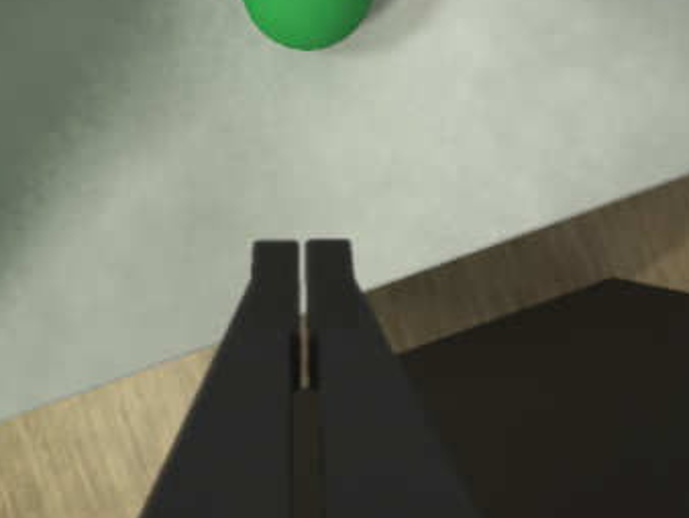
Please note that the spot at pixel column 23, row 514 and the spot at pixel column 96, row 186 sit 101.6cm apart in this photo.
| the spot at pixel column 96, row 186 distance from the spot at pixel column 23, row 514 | 101.6cm. |
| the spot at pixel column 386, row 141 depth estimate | 34.6cm. |
